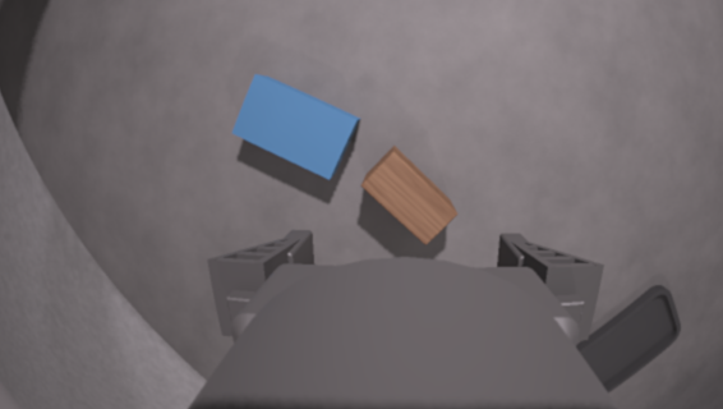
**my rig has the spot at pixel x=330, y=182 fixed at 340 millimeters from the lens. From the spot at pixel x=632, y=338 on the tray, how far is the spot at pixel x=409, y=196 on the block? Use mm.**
363 millimeters.

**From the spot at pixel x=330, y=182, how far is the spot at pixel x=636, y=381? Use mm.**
510 millimeters.

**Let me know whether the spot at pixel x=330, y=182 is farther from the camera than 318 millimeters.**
Yep.

